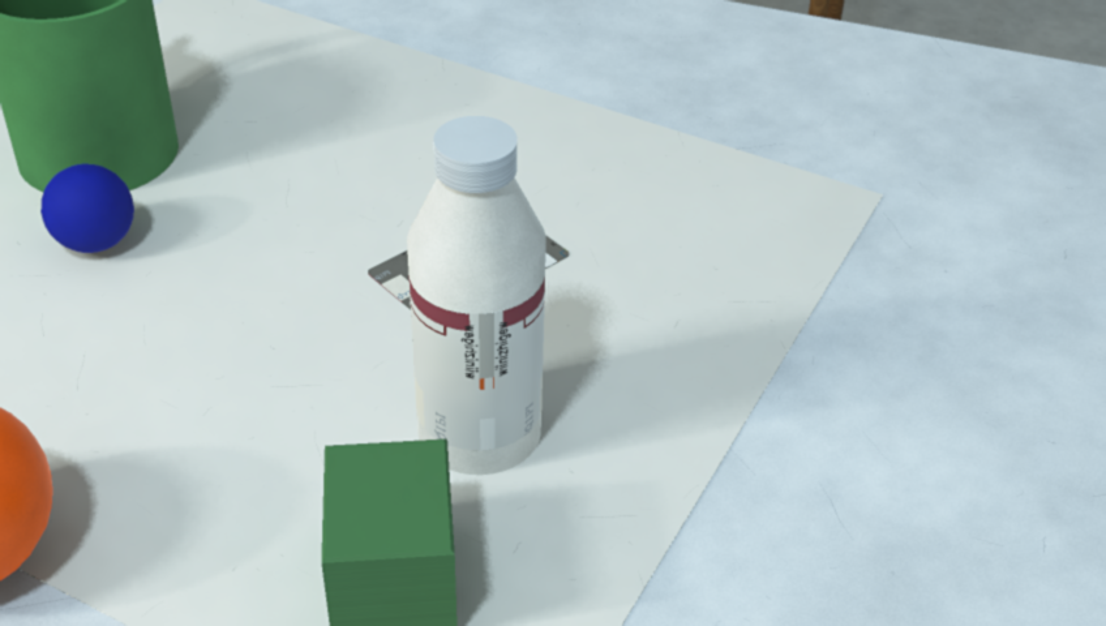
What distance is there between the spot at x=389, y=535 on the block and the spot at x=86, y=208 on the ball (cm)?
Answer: 26
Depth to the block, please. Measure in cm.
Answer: 49.2
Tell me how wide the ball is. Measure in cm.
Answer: 4.2
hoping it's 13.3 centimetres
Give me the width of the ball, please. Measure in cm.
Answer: 4.2
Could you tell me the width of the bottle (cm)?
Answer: 5.1
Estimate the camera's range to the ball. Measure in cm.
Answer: 65.3
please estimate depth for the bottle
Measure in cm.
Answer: 51.7
